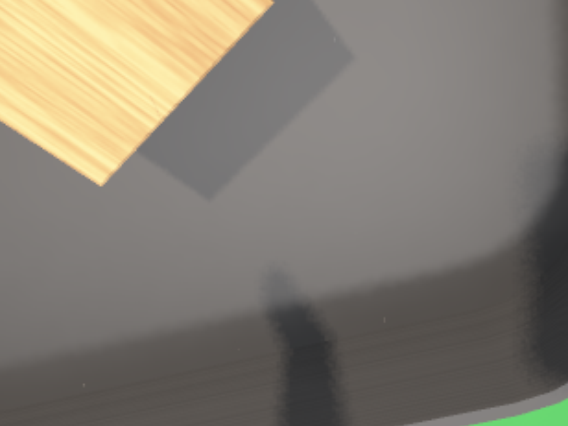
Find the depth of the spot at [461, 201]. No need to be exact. 23 cm
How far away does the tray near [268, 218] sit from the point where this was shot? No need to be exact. 23 cm
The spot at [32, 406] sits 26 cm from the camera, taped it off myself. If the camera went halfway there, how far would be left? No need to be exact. 13 cm
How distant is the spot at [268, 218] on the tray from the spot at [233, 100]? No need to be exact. 3 cm
